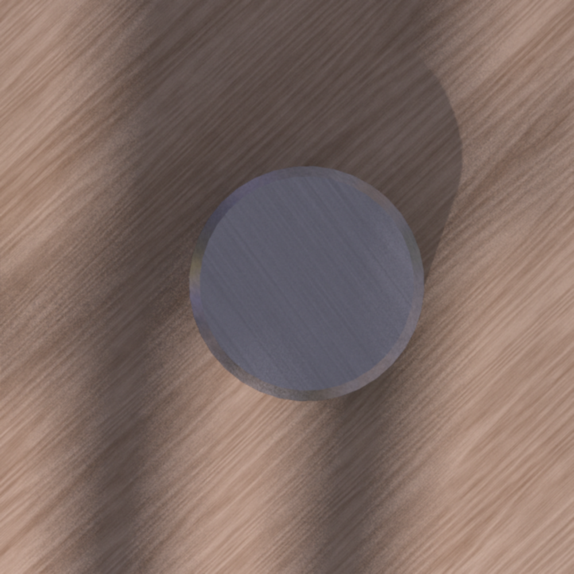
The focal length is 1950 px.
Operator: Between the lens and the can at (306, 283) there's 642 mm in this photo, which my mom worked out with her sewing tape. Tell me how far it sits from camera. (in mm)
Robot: The depth is 642 mm.
